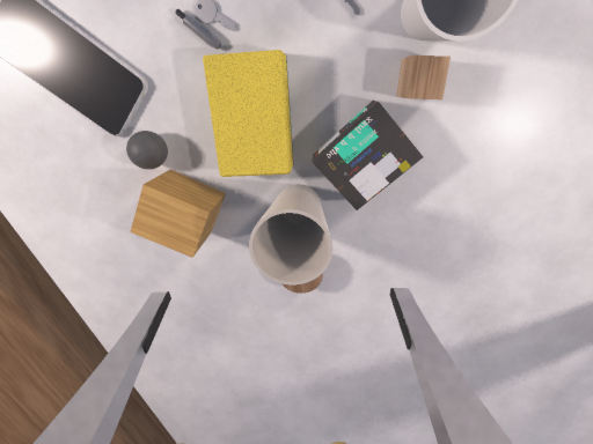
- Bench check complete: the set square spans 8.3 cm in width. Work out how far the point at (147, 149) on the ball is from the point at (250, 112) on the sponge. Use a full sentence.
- A string stretched from the point at (147, 149) on the ball to the point at (250, 112) on the sponge would measure 11.1 cm.
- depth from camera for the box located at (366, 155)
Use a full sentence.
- Along the camera's viewing axis, the box located at (366, 155) is 32.4 cm out.
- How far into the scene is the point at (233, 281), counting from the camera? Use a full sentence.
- Measured from the camera, the point at (233, 281) is 43.2 cm away.
